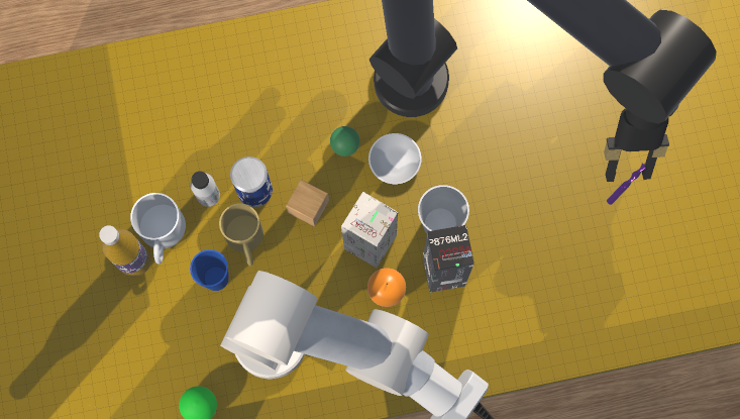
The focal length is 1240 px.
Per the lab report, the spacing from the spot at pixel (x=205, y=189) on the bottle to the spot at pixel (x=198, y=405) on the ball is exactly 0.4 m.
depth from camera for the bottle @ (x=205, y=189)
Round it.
2.3 m.
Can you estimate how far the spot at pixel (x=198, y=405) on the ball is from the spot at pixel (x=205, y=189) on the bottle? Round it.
0.4 m.
